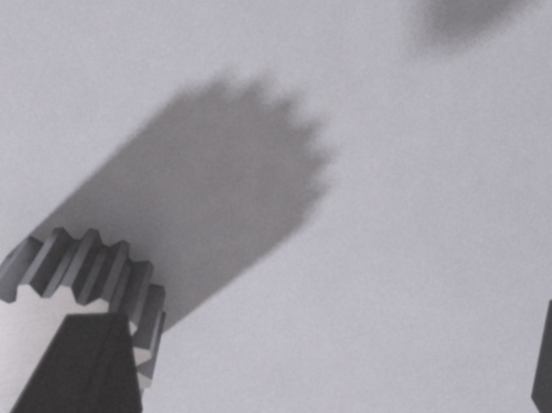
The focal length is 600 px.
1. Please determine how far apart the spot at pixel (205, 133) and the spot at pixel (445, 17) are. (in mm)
The vector from the spot at pixel (205, 133) to the spot at pixel (445, 17) has a length of 55 mm.
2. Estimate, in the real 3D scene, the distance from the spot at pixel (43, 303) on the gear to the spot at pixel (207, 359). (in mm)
From the spot at pixel (43, 303) on the gear to the spot at pixel (207, 359) it is 52 mm.
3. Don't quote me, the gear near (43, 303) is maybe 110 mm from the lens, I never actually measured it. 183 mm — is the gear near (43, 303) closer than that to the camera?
Yes
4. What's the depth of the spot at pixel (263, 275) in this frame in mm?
The depth of the spot at pixel (263, 275) is 145 mm.
